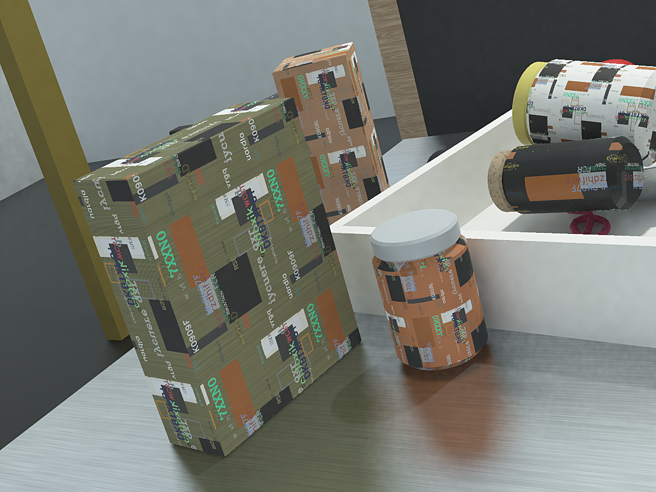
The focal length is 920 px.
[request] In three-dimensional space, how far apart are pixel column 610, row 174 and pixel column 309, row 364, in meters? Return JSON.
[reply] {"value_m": 0.287}
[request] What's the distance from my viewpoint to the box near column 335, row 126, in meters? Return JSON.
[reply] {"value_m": 0.851}
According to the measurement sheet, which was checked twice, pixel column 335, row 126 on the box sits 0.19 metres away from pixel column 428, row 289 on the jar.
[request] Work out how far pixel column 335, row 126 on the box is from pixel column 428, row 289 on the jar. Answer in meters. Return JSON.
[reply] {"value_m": 0.19}
